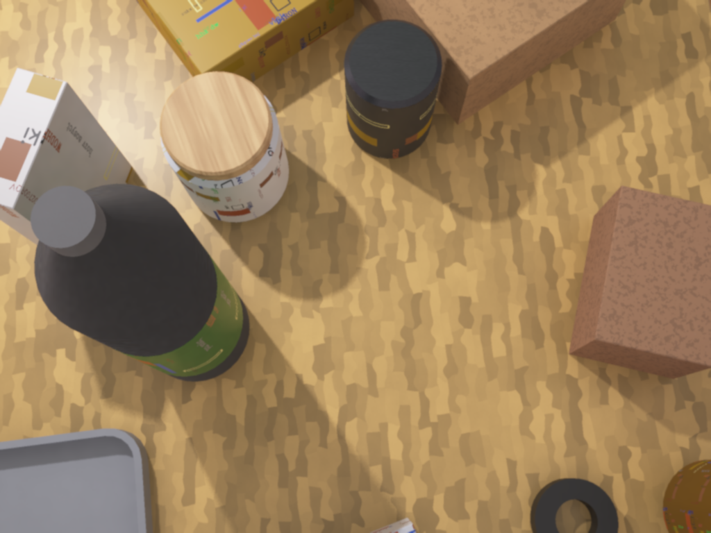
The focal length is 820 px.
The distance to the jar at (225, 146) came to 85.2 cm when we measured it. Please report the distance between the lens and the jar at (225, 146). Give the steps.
Depth = 85.2 cm (as stated)
No estimate is needed, so the answer is 85.2 cm.
